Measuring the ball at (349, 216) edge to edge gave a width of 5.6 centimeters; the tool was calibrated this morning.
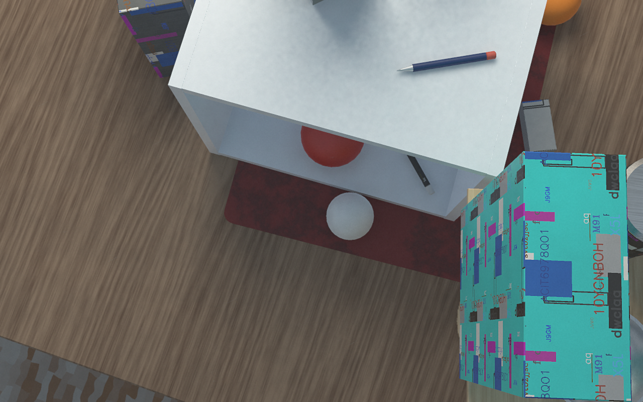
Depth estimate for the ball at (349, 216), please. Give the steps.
Actual size = 5.6 cm, as given
Edge pixels: (326, 216), (373, 216)
Size in the image = 373 - 326 = 47 px
Focal length ≈ 820 px
Distance from the camera = focal length * actual size / size in the image = 820 * 5.6 / 47 = 97.7 cm
